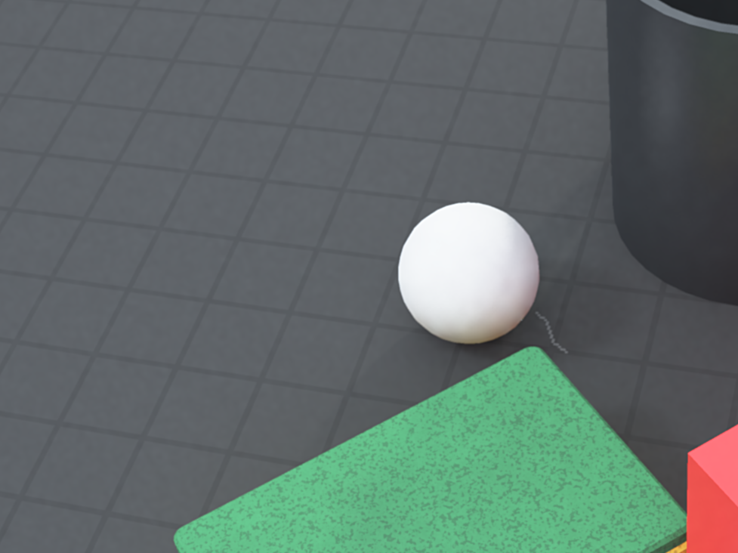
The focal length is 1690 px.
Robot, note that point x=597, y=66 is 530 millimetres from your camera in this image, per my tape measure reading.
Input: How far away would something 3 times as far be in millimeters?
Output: 1590 millimetres
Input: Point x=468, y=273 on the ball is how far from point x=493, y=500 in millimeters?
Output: 69 millimetres
